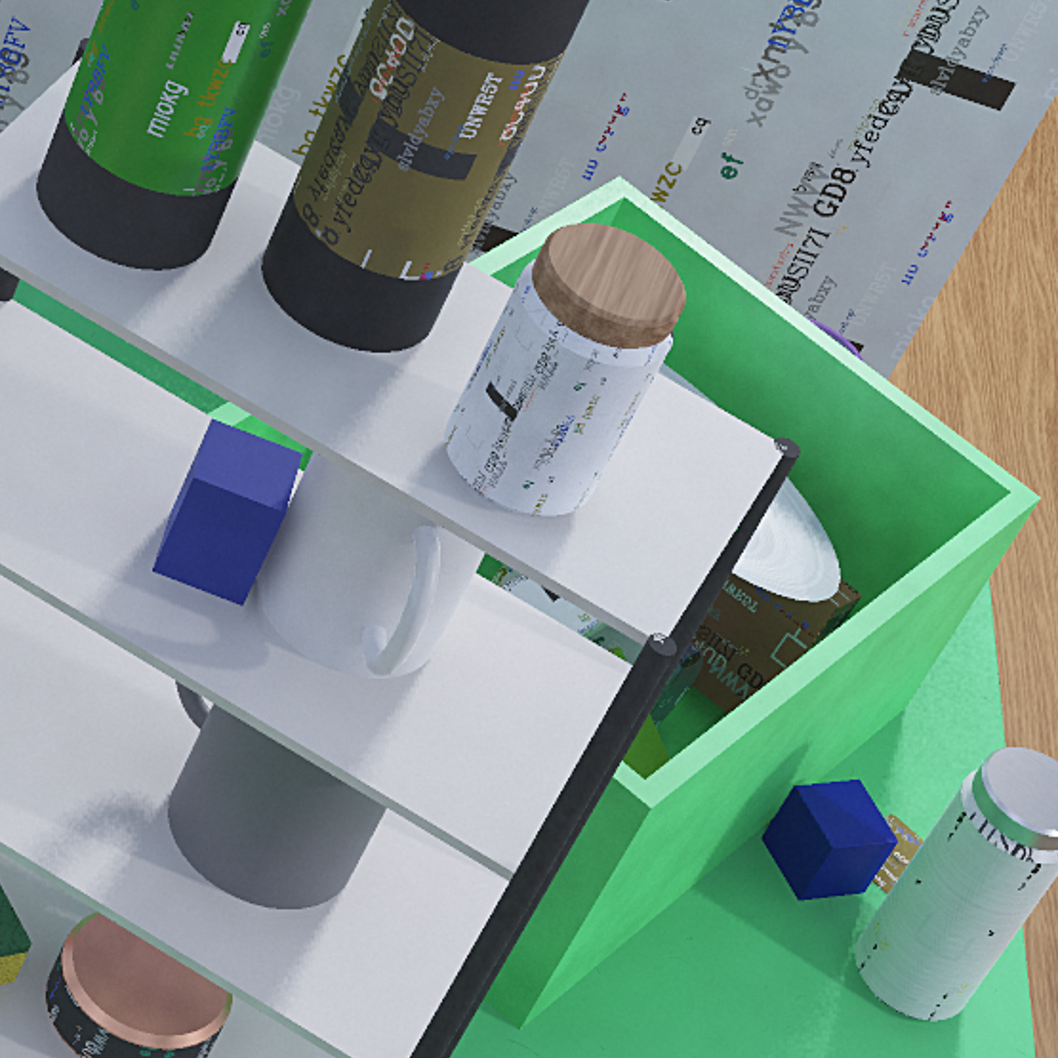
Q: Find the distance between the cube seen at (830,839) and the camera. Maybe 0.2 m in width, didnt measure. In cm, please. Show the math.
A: Physical size: about 6.1 cm
Edges: (781, 869), (878, 808)
Size in pixels = sqrt((878 - 781)^2 + (869 - 808)^2) = 115 px
Focal length: about 3870 px
Depth = focal length * physical size / size in pixels = 3870 * 6.1 / 115 = 205.3 cm
